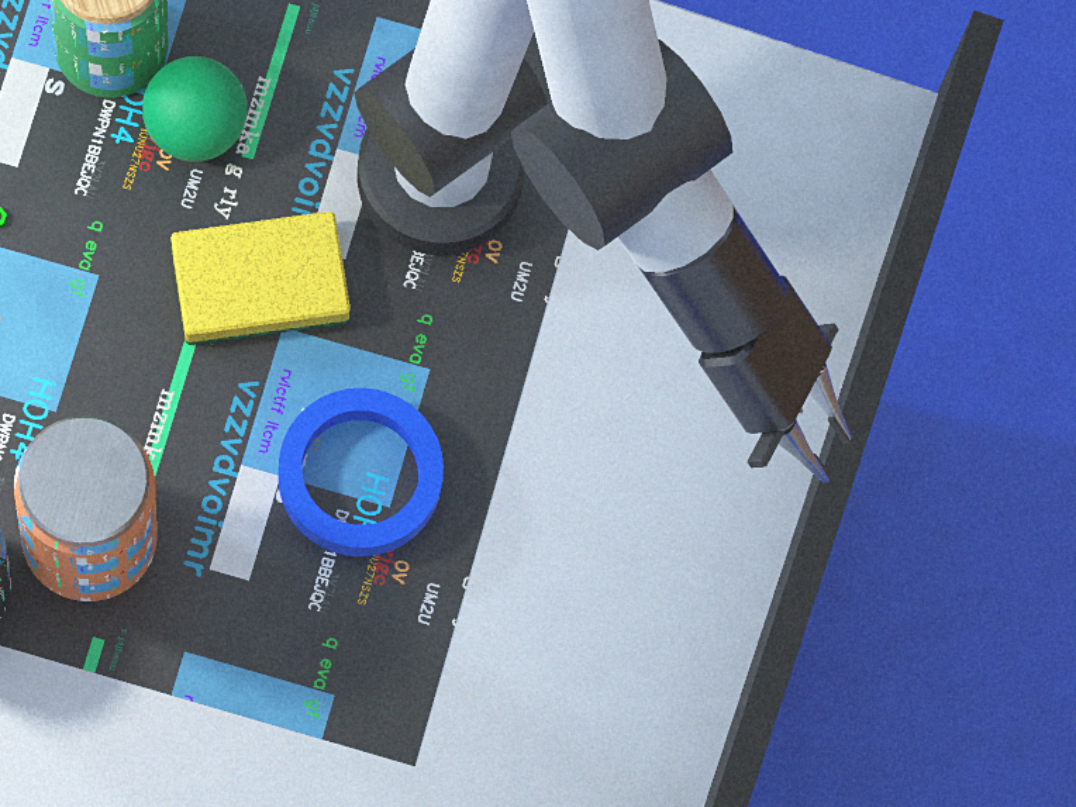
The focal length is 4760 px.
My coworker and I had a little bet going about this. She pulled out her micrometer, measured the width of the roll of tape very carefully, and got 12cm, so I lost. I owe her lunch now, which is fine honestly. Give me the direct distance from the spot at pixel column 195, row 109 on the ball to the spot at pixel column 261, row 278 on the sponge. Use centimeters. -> 14
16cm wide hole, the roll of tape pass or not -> yes
